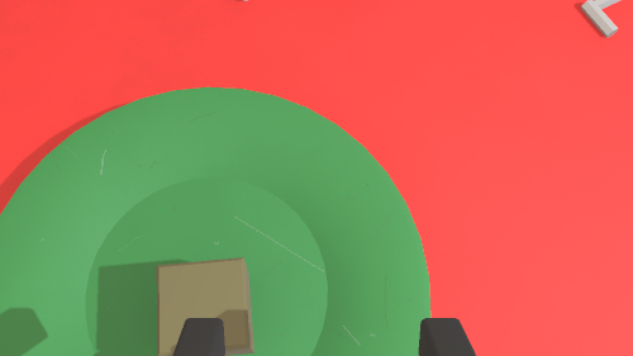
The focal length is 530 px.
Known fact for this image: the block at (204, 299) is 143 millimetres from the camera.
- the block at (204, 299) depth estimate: 143 millimetres
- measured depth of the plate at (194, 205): 179 millimetres
